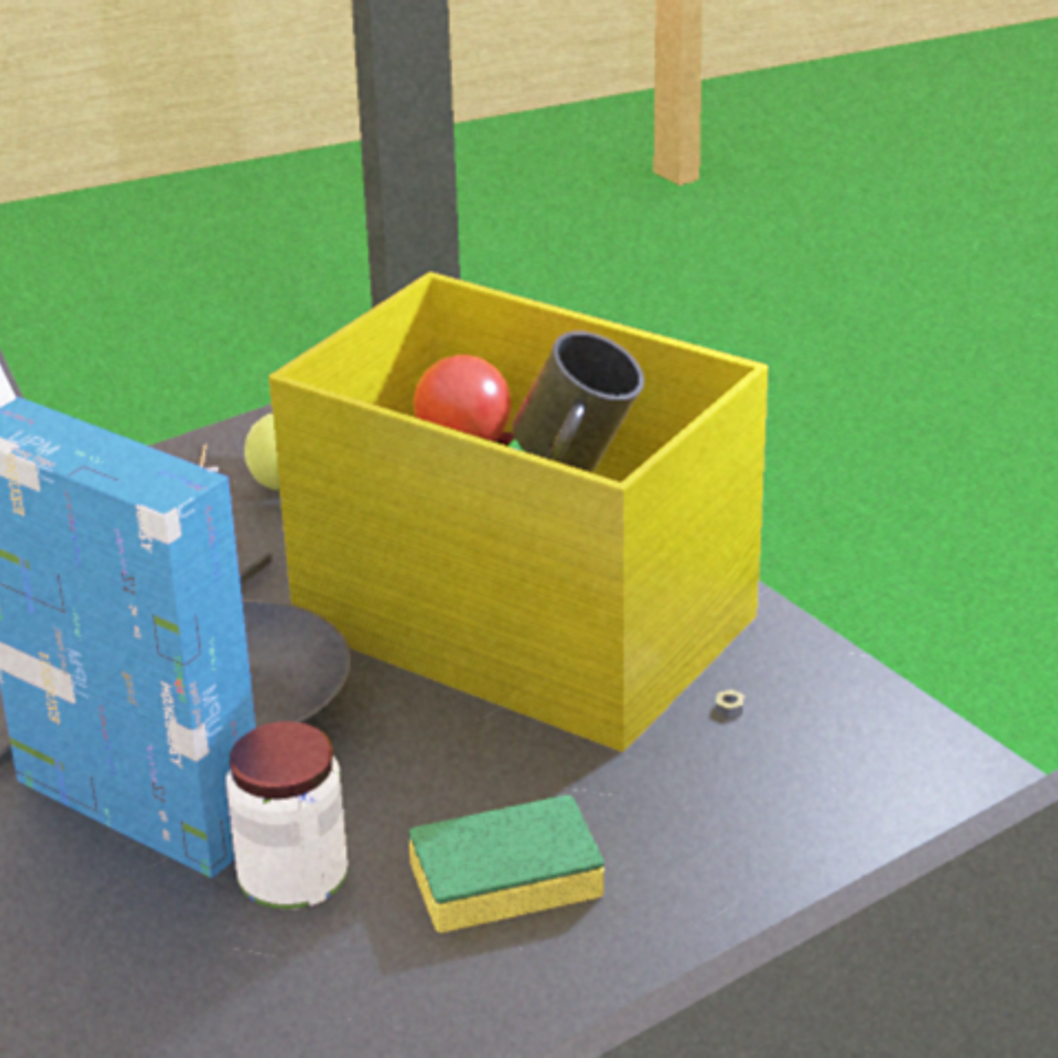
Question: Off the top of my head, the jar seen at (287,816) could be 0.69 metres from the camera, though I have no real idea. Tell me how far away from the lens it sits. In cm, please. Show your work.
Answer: Physical size ≈ 12.0 cm
Endpoints: (277, 723), (295, 907)
Size in the image = sqrt((295 - 277)^2 + (907 - 723)^2) = 185 px
Focal length ≈ 2210 px
Depth = focal length * physical size / size in the image = 2210 * 12.0 / 185 = 143.4 cm
